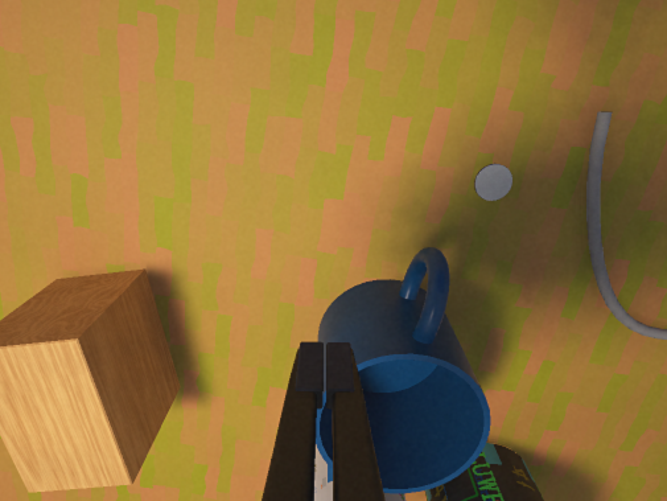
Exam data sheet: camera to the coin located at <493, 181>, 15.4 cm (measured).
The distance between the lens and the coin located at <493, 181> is 15.4 cm.
